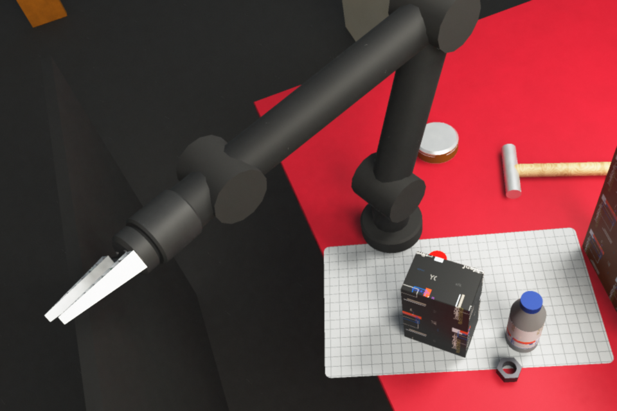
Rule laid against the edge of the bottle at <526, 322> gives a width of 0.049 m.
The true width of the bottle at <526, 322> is 0.049 m.
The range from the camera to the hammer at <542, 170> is 1.147 m.
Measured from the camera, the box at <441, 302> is 0.874 m away.
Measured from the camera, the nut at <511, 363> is 0.955 m away.
